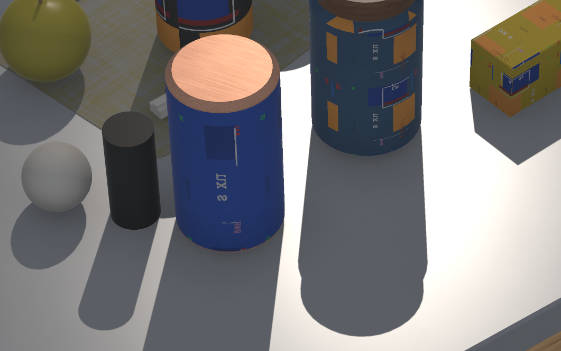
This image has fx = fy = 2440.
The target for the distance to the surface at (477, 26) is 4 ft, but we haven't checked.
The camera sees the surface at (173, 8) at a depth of 5 ft.
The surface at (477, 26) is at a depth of 5 ft.
